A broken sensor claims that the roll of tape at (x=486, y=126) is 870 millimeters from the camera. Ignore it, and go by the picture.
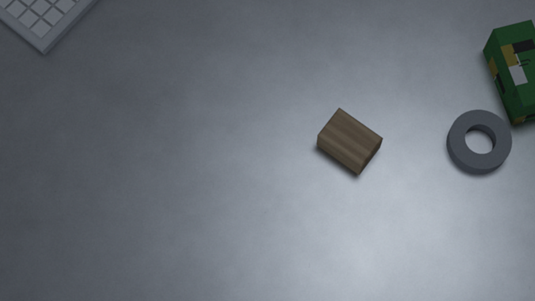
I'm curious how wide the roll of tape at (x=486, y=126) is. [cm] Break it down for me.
Distance ~ 96.9 cm
Endpoints: (451, 126), (506, 157)
Size in pixels = sqrt((506 - 451)**2 + (157 - 126)**2) = 63 px
Focal length ~ 940 px
Physical size = distance * size in pixels / focal length = 96.9 * 63 / 940 = 6.5 cm
